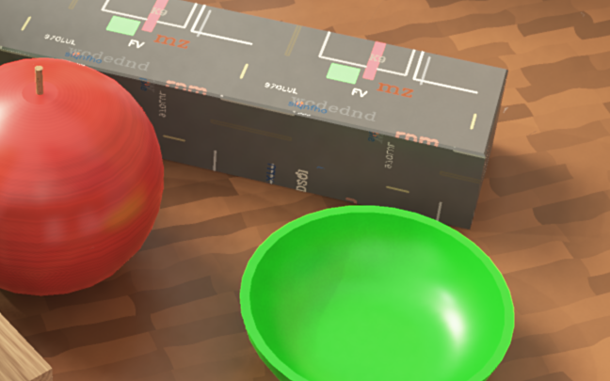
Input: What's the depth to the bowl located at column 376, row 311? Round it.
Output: 22 inches
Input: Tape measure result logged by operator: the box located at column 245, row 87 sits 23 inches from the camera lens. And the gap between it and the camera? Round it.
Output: 23 inches
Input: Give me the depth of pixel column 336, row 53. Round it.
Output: 24 inches
